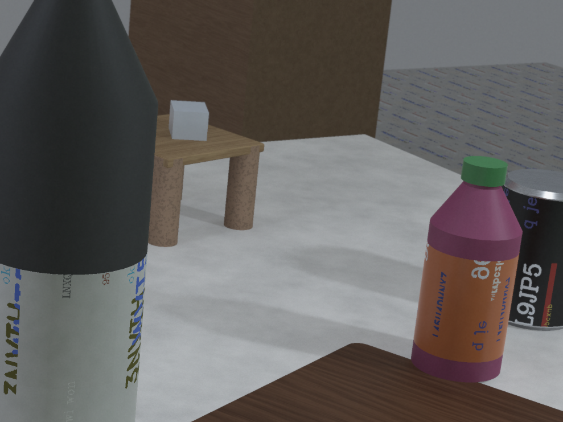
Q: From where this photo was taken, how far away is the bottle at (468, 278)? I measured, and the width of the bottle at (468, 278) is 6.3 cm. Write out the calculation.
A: True size = 6.3 cm (as stated)
Opposite edges: (424, 261), (515, 275)
Size in pixels = sqrt((515 - 424)**2 + (275 - 261)**2) = 92 px
Focal length ~ 1490 px
Depth = focal length * true size / size in pixels = 1490 * 6.3 / 92 = 102.0 cm
